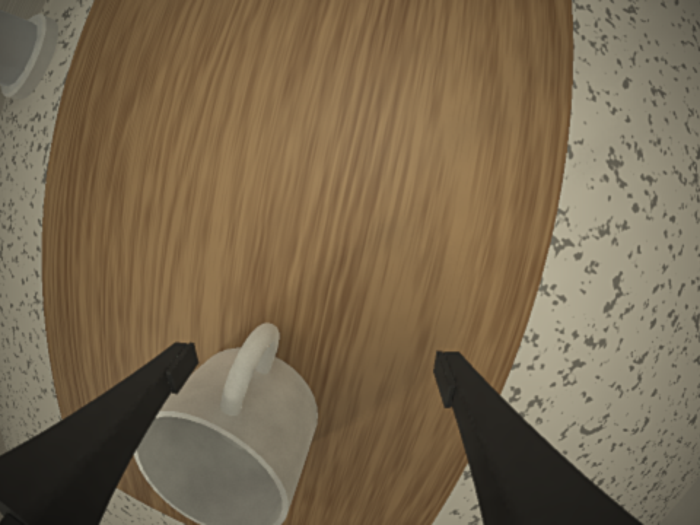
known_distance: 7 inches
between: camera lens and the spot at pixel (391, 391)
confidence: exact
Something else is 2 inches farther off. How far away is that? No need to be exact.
That would be 9 inches.
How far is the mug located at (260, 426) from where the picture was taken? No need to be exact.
The depth is 5 inches.
